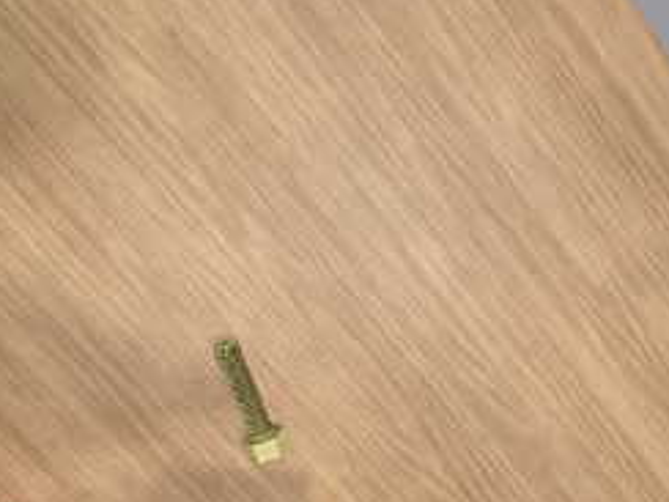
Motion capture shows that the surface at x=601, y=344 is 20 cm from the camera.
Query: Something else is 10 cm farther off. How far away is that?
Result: 30 cm
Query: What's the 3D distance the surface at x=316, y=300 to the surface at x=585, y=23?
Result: Around 10.3 cm
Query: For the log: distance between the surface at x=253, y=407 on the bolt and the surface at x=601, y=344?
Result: Around 10.7 cm
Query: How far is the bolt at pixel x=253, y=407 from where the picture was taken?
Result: Around 18.1 cm
